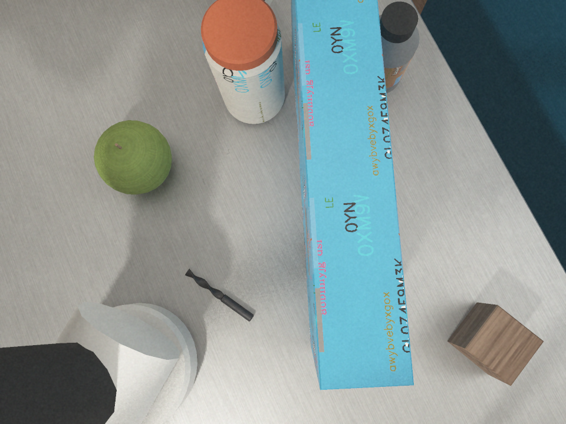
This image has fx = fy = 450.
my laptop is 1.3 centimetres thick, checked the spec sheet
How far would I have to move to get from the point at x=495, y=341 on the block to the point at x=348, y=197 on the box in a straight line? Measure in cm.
21.5 centimetres
